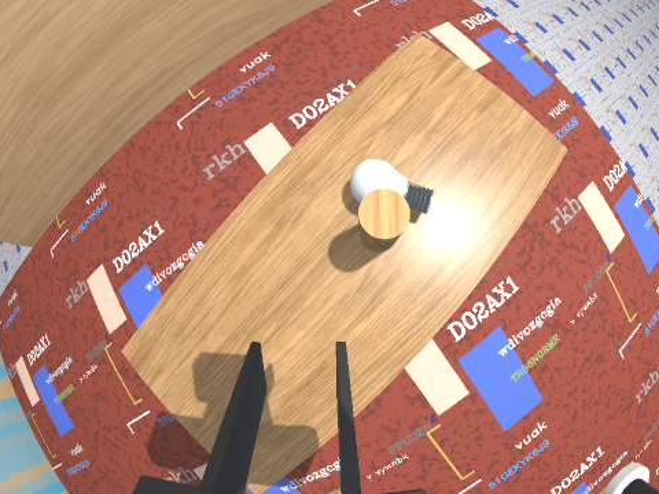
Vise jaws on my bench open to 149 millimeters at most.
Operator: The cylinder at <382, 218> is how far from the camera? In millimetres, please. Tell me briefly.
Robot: It's about 228 millimeters away.
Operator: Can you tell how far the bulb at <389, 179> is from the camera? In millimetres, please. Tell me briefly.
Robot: Roughly 275 millimeters.
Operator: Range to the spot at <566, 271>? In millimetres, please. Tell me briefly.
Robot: I'd estimate 288 millimeters.
